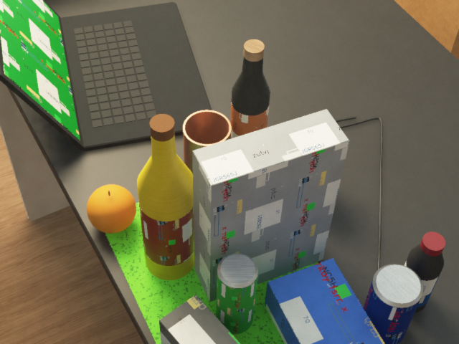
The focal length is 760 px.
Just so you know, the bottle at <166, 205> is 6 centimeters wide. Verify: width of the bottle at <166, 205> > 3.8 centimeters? yes
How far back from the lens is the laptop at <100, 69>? The depth is 118.7 centimeters.
